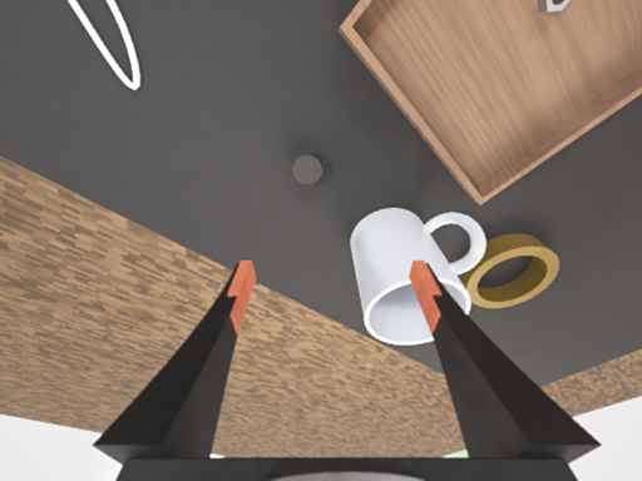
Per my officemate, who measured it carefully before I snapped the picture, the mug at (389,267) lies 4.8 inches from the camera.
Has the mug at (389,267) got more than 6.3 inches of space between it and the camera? nope
